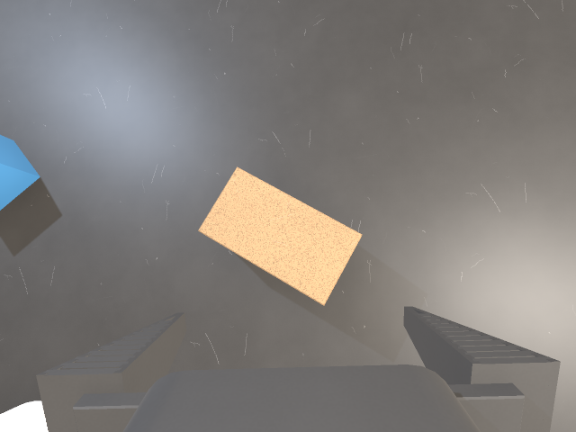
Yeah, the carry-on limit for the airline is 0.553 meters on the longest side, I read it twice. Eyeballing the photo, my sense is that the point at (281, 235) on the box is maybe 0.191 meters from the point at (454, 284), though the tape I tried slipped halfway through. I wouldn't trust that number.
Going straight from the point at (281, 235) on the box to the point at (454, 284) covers 0.163 meters.
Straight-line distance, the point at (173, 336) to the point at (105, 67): 0.332 meters.
